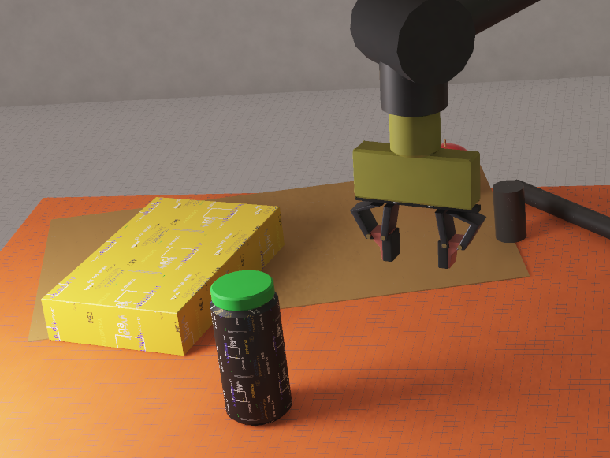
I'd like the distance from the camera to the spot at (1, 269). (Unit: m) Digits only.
2.02
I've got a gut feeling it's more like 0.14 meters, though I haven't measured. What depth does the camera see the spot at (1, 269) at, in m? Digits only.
2.02
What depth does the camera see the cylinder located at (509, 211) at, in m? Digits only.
1.91
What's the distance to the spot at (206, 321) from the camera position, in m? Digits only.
1.8
